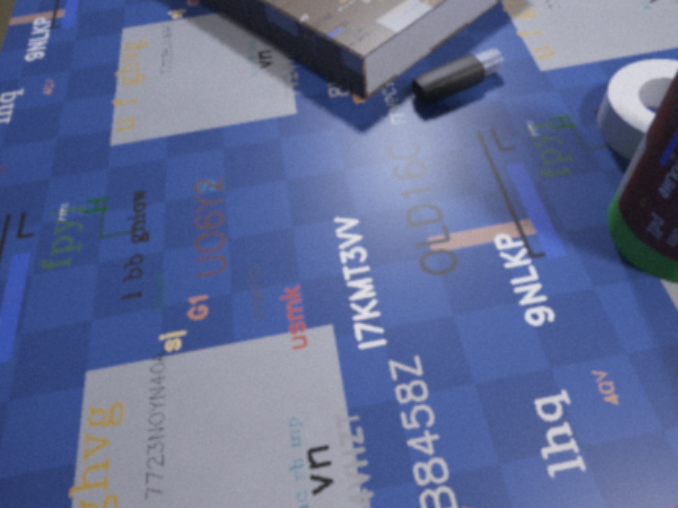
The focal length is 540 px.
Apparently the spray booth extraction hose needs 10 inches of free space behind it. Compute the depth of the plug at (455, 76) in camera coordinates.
around 12 inches
